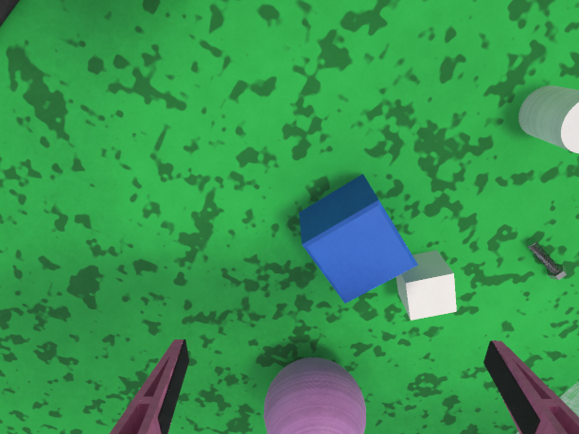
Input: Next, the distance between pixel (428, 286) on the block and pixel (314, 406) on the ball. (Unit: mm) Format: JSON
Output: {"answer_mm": 81}
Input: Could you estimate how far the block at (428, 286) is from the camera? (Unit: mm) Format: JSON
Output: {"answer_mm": 194}
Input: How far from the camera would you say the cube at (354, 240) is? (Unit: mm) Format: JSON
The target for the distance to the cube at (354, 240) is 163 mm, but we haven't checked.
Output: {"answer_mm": 168}
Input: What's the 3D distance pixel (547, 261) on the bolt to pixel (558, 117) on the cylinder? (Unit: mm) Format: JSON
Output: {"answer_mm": 86}
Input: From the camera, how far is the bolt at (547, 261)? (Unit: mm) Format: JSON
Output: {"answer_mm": 210}
